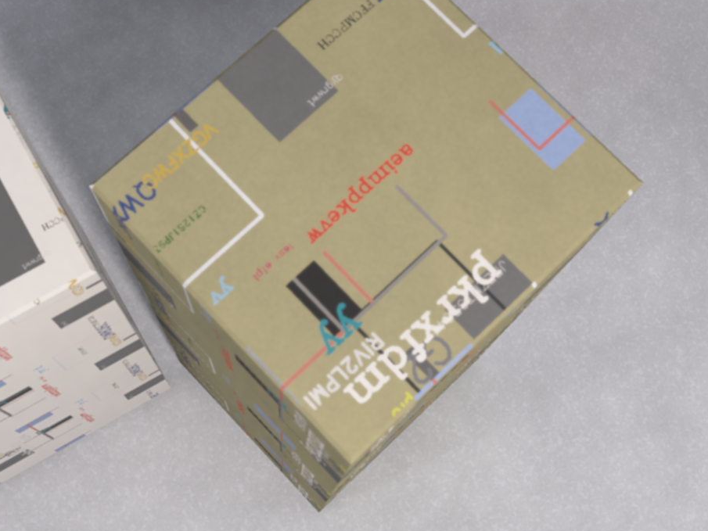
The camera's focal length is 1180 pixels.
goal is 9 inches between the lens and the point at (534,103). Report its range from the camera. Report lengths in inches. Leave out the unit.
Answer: 8.7
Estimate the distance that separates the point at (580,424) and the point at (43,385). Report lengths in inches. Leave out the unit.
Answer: 7.4
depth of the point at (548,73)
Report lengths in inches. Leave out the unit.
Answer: 17.1
